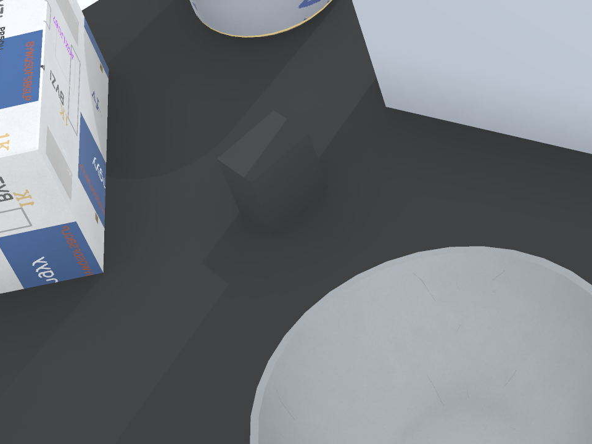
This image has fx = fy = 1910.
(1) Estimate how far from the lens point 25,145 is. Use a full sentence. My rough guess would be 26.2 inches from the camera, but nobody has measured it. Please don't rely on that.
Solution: The depth of point 25,145 is 28.9 inches.
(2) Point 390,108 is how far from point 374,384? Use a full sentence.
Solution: In the real scene, point 374,384 and point 390,108 are separated by 5.9 inches, point to point.
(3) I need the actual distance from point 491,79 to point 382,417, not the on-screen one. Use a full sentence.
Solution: A straight line from point 491,79 to point 382,417 would be 5.8 inches long.
